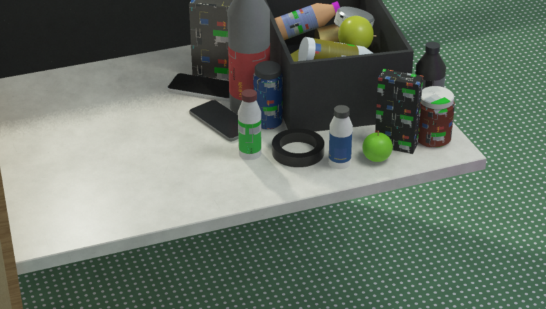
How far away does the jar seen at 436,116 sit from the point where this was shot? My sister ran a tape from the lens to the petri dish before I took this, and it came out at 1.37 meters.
2.37 meters.
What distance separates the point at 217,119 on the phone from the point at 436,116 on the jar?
0.46 meters.
